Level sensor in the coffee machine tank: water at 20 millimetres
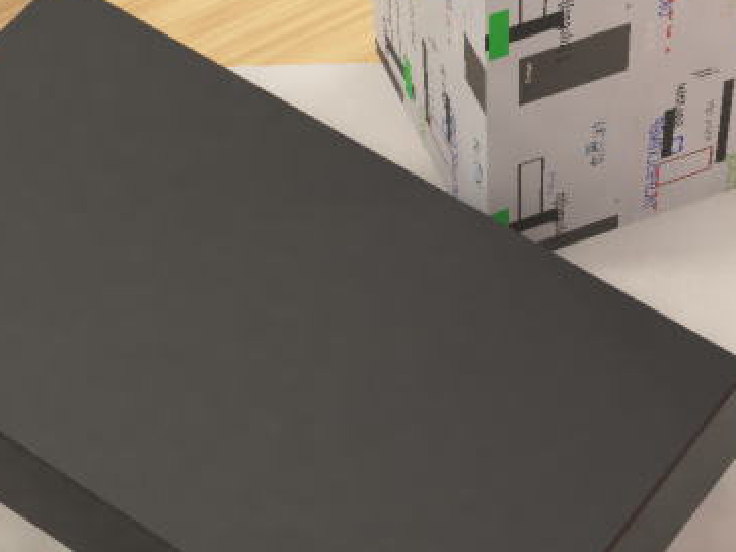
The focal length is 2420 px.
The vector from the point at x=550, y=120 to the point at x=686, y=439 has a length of 62 millimetres.
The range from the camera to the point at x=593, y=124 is 418 millimetres.
